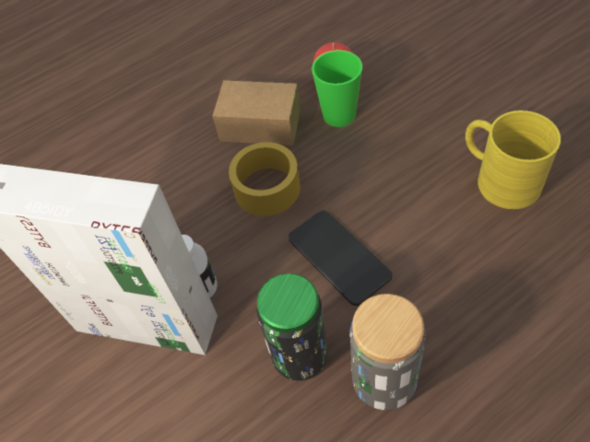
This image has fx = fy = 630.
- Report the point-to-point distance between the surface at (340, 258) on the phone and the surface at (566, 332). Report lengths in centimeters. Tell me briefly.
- The distance is about 28.8 centimetres.
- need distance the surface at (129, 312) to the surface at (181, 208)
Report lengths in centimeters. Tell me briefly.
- The distance is about 23.1 centimetres.
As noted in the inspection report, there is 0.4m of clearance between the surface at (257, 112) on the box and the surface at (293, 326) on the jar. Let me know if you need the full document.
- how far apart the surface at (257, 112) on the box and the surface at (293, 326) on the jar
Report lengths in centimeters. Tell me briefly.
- Straight line: 40 centimetres.
